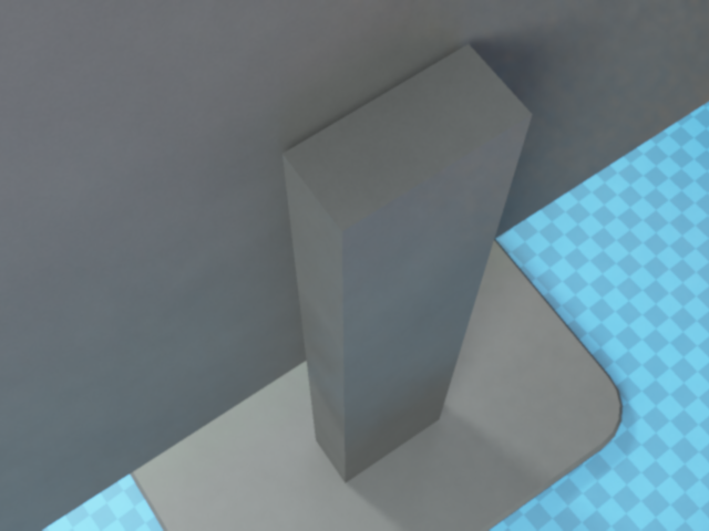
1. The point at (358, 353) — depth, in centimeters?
31.7 cm
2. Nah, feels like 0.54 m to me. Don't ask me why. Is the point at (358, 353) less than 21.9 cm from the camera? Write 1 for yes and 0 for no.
0
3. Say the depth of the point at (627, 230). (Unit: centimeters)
54.3 cm
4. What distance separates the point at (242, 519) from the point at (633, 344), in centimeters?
21.3 cm
